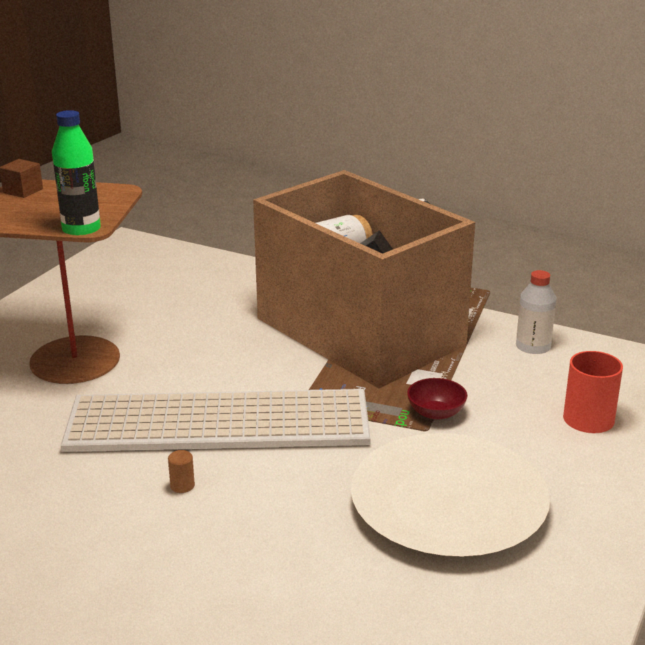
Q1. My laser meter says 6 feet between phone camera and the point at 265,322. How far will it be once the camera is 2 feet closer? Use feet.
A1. 4 feet

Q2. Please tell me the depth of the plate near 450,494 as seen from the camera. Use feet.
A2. 4.6 feet

